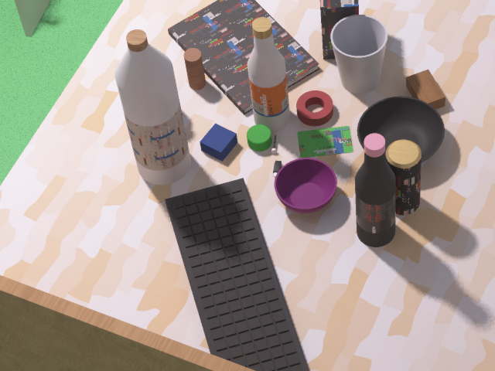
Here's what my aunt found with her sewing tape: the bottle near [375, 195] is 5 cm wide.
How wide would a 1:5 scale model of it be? 1 cm
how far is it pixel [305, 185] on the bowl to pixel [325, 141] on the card 8 cm
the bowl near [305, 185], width 8 cm
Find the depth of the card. 196 cm
